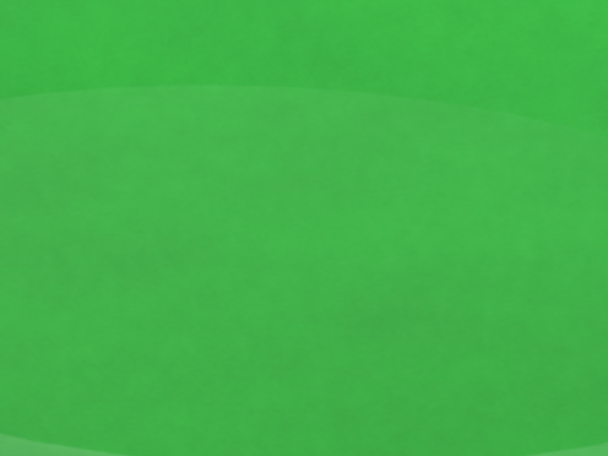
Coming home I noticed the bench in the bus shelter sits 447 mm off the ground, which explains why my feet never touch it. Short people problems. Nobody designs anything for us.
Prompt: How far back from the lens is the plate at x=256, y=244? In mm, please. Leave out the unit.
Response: 350

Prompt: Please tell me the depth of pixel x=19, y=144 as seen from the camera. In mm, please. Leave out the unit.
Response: 384

